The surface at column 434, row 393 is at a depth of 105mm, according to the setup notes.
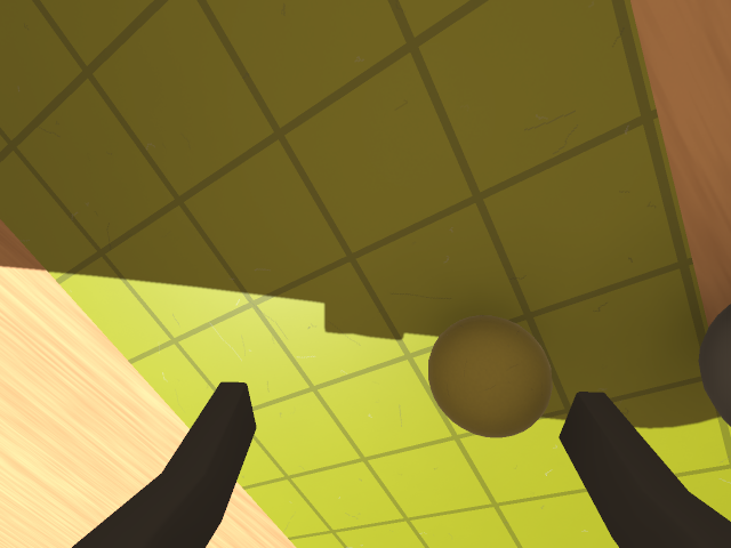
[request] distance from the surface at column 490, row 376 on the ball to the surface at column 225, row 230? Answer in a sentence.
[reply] It comes to 101mm.
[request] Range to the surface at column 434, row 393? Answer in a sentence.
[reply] The camera is 105mm from the surface at column 434, row 393.
